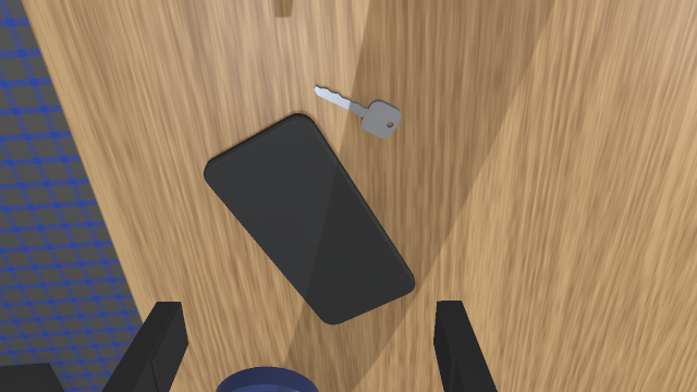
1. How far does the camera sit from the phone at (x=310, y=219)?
0.32 metres
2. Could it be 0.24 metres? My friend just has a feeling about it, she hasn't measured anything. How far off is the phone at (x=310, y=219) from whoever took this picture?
0.32 metres
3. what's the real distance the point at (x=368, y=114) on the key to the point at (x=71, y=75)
0.163 metres
